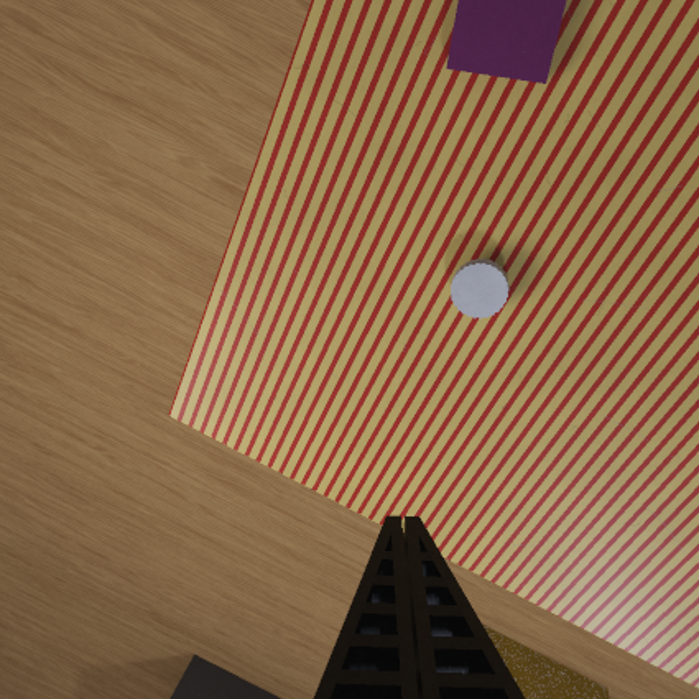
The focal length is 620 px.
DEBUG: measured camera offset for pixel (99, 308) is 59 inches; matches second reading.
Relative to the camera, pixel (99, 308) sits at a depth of 59 inches.
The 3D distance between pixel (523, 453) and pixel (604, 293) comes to 4.9 inches.
